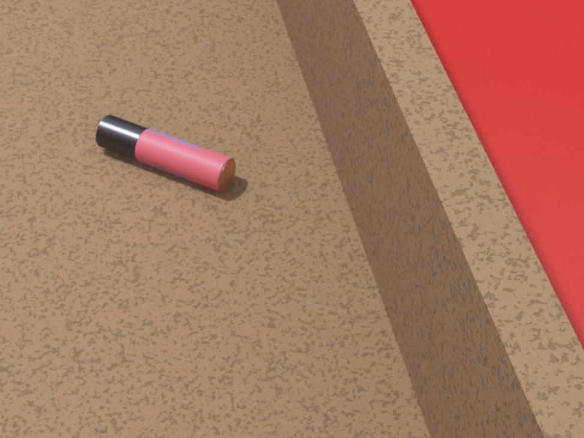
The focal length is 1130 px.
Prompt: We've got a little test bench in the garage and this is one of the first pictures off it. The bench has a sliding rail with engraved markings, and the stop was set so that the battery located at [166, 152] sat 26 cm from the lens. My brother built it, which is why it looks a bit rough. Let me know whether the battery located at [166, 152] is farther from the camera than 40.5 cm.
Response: No

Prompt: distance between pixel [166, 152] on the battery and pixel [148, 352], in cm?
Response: Approx. 5.3 cm

